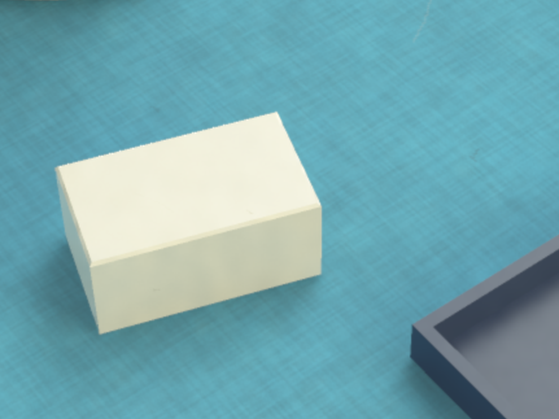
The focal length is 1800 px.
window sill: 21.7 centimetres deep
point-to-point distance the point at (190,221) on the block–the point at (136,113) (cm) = 7.6
